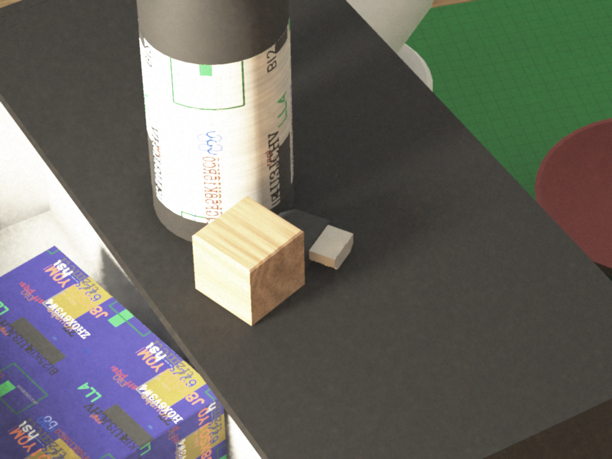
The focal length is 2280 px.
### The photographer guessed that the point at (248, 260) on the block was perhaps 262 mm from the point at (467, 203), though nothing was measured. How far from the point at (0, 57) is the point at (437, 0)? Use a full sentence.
The 3D distance between the point at (437, 0) and the point at (0, 57) comes to 1947 mm.

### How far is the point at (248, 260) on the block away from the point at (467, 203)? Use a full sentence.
The direct distance between the point at (248, 260) on the block and the point at (467, 203) works out to 130 mm.

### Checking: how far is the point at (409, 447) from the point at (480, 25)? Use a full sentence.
The distance from the point at (409, 447) to the point at (480, 25) is 692 mm.

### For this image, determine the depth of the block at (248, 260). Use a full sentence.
Along the camera's viewing axis, the block at (248, 260) is 1014 mm out.

